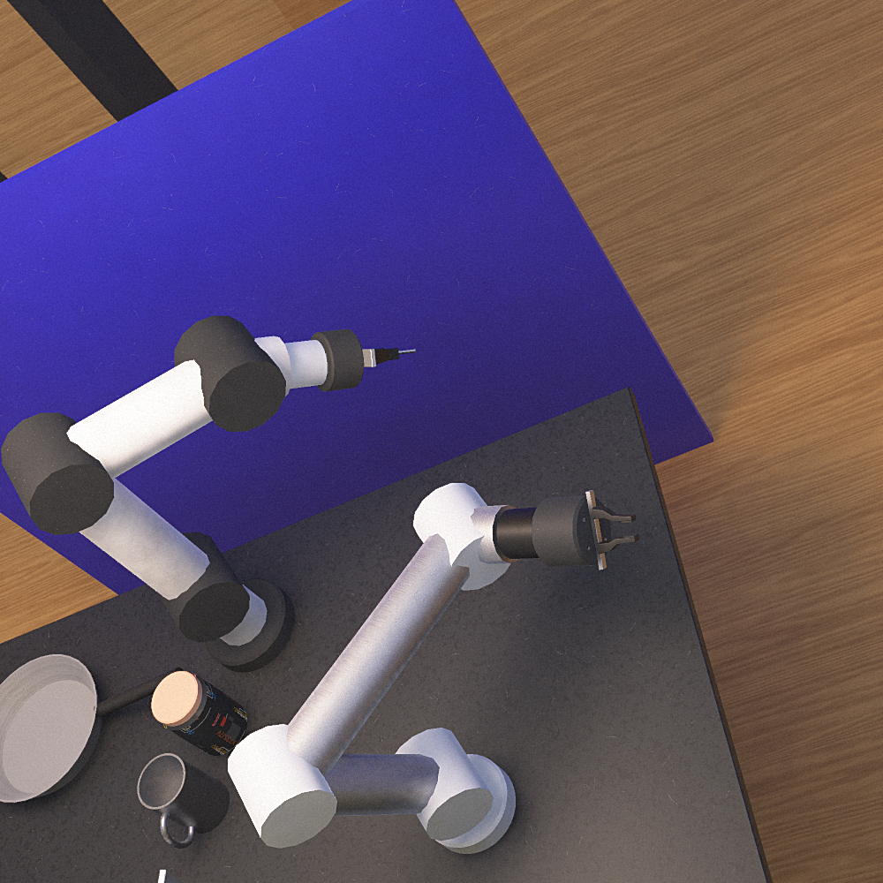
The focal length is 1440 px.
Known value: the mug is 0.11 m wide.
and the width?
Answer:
0.11 m
